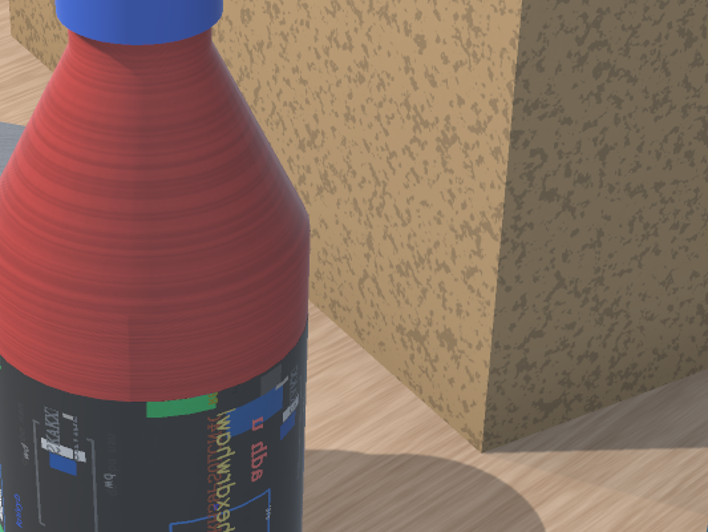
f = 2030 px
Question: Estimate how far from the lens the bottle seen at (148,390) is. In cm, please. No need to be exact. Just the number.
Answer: 37

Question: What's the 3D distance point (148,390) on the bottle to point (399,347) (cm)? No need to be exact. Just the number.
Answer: 21

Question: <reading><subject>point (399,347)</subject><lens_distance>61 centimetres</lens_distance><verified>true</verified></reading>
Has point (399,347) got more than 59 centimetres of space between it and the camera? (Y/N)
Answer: Y.

